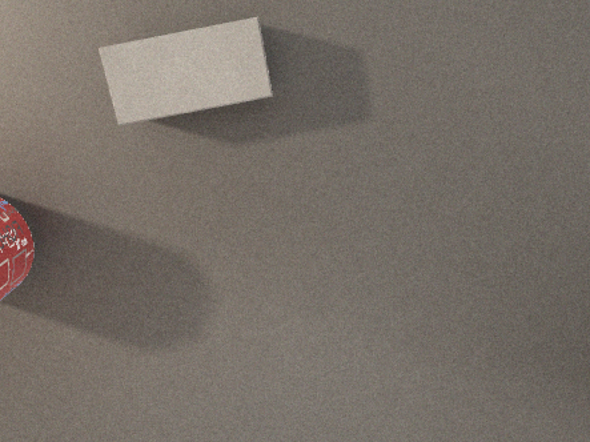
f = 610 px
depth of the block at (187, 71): 0.328 metres
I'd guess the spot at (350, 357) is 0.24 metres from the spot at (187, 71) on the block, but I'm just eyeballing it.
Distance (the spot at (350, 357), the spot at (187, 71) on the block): 0.228 metres
